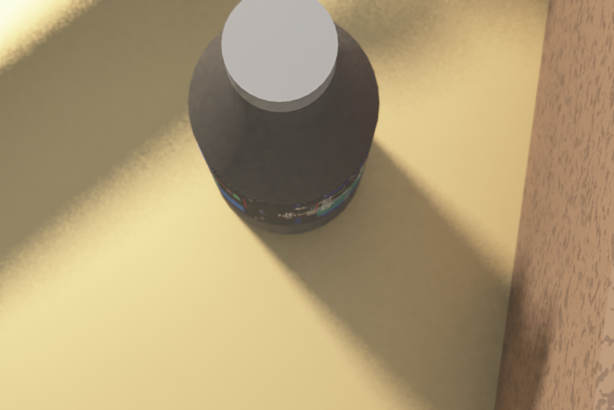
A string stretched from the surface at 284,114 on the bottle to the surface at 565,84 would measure 0.16 meters.
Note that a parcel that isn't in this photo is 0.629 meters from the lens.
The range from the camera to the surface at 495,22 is 0.665 meters.
